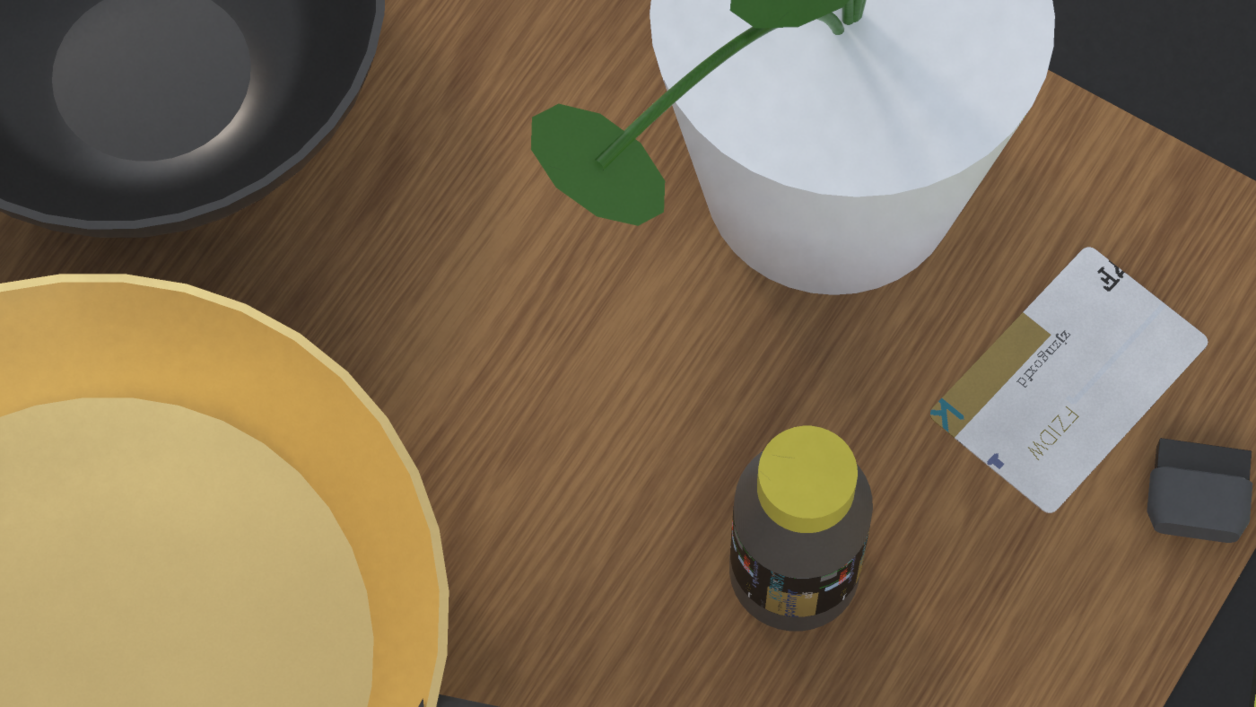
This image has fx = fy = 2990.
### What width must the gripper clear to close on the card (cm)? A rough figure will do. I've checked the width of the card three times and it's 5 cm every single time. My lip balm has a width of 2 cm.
5 cm, going by the figure you gave.

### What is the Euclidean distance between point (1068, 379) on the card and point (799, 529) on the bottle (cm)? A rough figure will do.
14 cm

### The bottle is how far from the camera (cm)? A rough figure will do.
The camera is 84 cm from the bottle.

